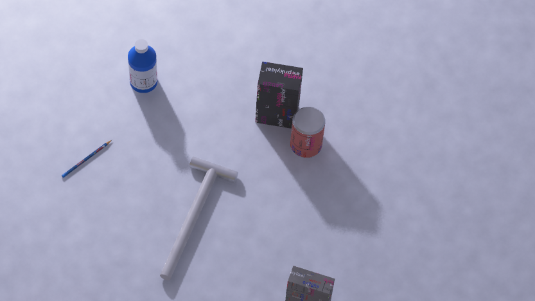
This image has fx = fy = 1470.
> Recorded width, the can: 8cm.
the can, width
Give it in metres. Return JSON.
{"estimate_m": 0.08}
